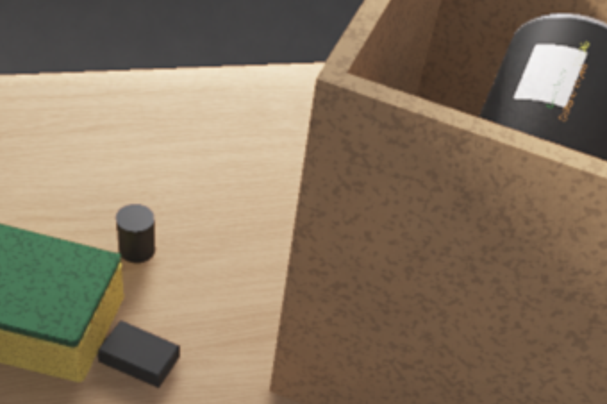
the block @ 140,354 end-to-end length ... 42 mm
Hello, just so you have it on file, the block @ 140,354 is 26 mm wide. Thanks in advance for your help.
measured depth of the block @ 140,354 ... 474 mm
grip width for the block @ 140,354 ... 26 mm
